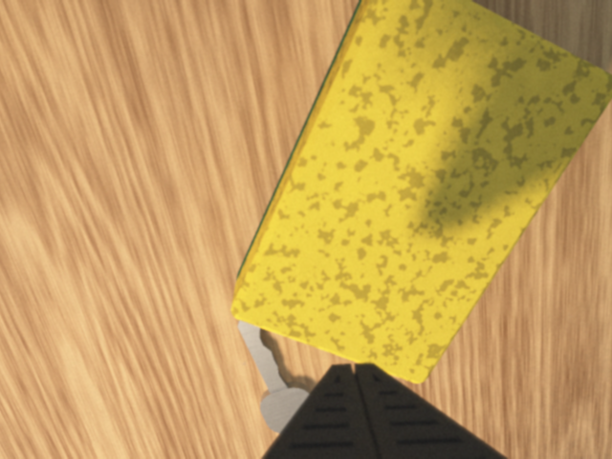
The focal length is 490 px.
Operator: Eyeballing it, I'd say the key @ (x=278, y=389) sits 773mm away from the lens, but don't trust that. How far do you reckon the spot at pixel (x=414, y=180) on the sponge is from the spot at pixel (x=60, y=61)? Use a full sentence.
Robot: A string stretched from the spot at pixel (x=414, y=180) on the sponge to the spot at pixel (x=60, y=61) would measure 103mm.
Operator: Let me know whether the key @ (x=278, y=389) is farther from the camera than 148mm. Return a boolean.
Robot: True
